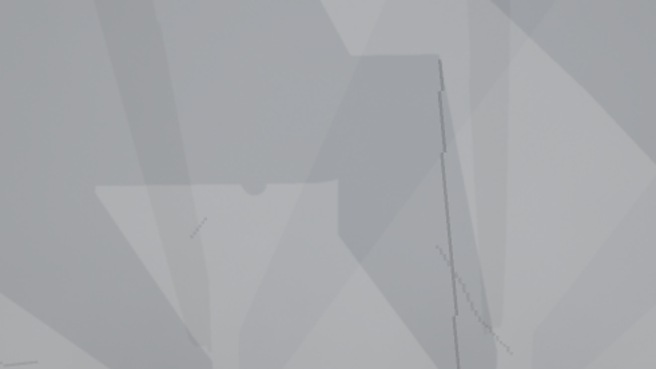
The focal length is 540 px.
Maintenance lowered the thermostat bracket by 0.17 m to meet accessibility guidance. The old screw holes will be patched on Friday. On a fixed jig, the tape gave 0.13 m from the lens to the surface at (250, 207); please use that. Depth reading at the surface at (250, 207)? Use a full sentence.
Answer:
The range from the camera to the surface at (250, 207) is 0.13 m.
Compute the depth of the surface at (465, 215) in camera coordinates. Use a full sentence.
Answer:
The camera is separated from the surface at (465, 215) by 0.129 m.
